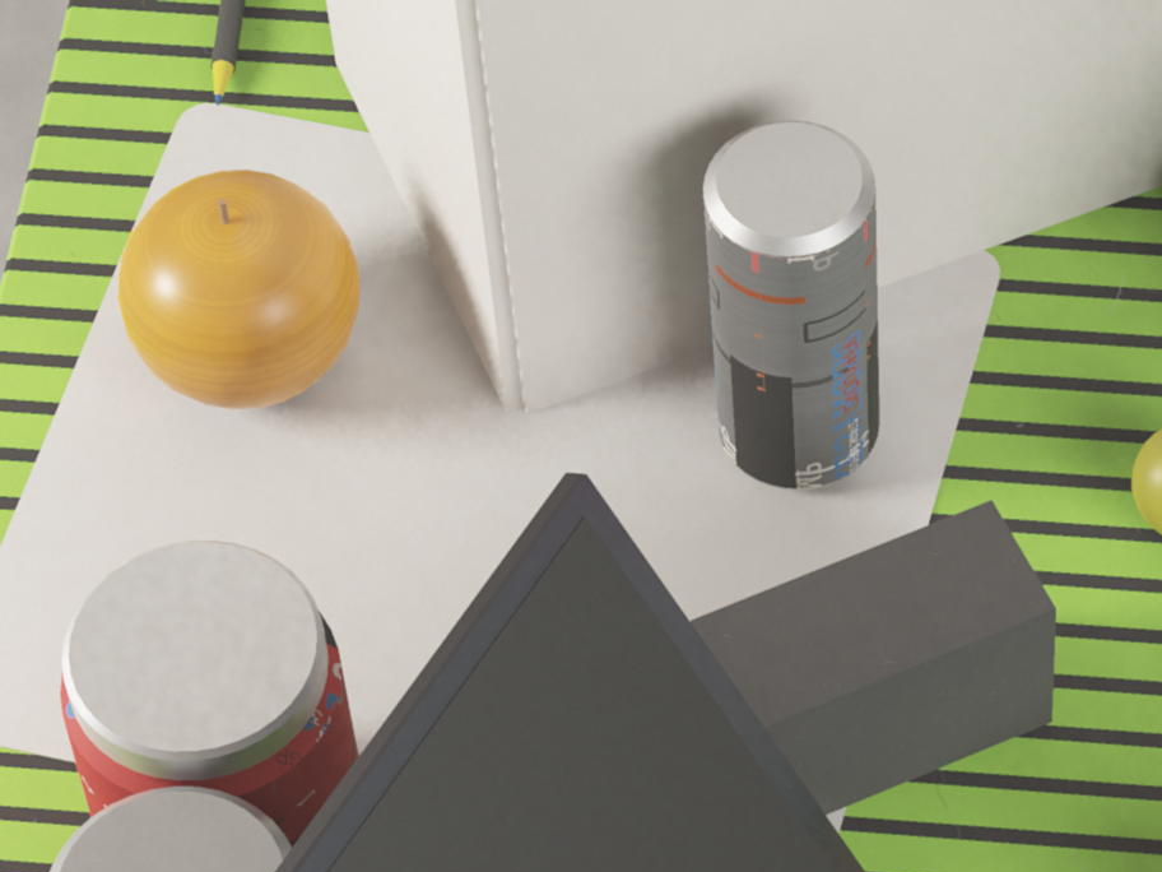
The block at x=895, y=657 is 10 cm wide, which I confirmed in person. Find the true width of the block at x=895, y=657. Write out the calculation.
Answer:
Real size ≈ 10.0 cm (from the question)
So the width is 10.0 cm.
